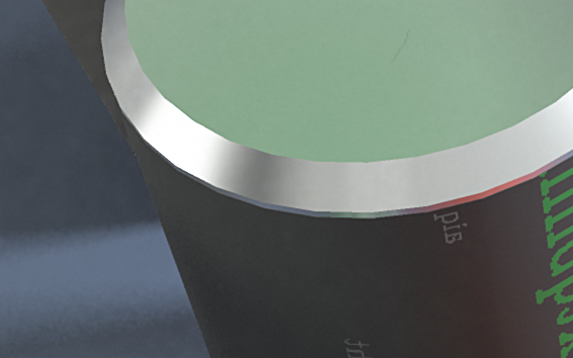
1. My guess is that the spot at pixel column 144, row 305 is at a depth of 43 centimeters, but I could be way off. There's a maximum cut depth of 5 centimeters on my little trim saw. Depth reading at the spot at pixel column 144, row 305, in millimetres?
About 347 mm.
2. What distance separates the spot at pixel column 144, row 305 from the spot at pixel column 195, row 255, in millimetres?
About 110 mm.
